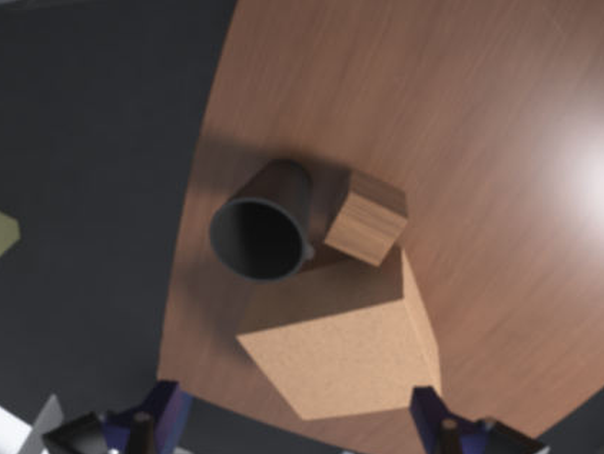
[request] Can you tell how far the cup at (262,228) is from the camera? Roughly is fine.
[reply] About 0.36 meters.
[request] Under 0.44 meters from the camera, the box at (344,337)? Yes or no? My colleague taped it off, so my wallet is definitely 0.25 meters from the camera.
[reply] Yes.
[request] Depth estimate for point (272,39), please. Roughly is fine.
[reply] About 0.31 meters.
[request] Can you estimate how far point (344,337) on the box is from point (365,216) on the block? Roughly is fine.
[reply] About 0.12 meters.
